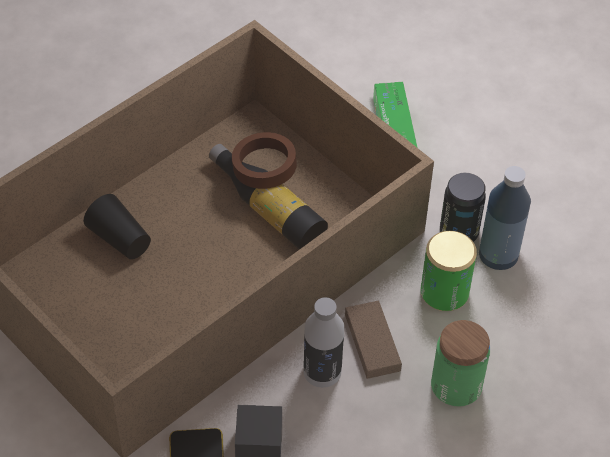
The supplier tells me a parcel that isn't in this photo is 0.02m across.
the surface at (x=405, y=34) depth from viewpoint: 2.51m
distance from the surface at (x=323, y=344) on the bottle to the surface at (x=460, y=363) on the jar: 0.19m
